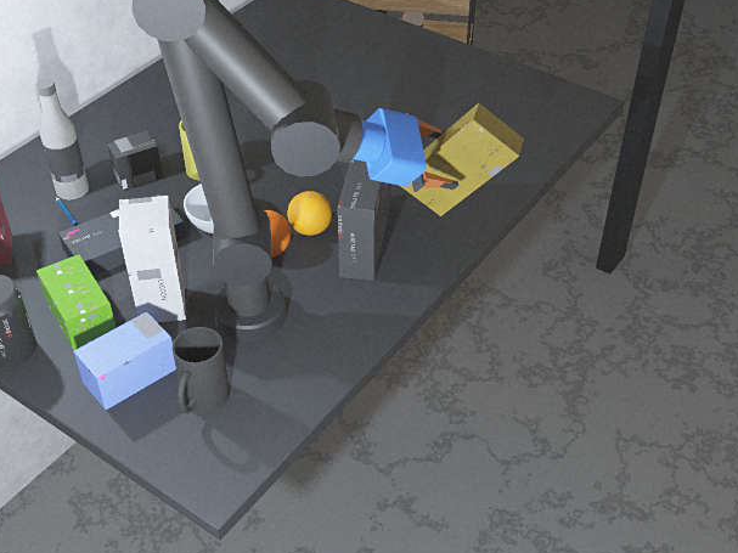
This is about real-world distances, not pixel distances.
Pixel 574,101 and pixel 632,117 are 0.61 m apart.
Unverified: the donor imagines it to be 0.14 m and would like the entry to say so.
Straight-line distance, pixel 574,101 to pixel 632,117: 0.61 m.
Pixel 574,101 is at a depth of 2.1 m.
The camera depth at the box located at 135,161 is 1.87 m.
